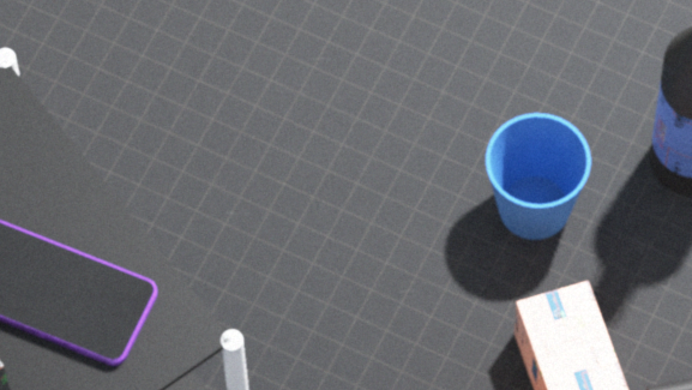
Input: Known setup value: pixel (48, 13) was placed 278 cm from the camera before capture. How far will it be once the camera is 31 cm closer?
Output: 247 cm
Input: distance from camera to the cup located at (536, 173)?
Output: 270 cm
